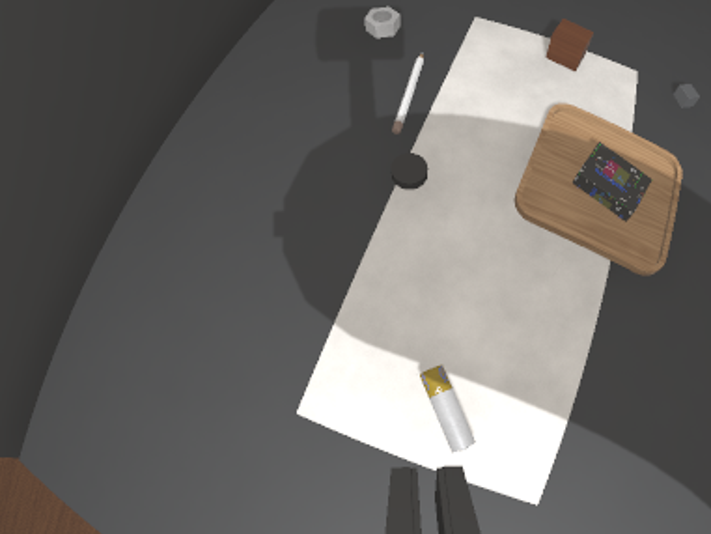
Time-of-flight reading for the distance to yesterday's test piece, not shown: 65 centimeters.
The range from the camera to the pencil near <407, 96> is 46 centimeters.
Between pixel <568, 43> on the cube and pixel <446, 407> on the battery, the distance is 42 centimeters.
